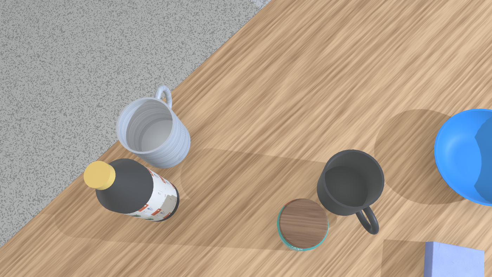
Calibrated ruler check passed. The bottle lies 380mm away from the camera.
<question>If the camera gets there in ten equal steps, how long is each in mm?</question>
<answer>38mm</answer>
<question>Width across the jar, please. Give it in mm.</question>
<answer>52mm</answer>
